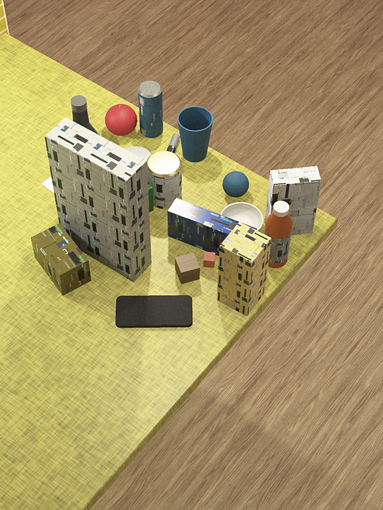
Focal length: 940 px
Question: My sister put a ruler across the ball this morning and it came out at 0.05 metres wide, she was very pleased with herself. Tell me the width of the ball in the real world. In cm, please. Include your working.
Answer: Real size = 5.0 cm (your figure)
There's nothing to calculate: the width is 5.0 cm.
